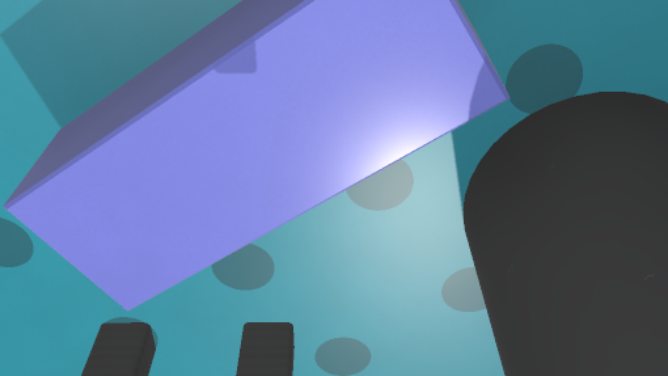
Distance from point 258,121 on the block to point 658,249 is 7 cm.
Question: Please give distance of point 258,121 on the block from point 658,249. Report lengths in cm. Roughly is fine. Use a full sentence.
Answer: The distance from point 258,121 on the block to point 658,249 is 7 cm.

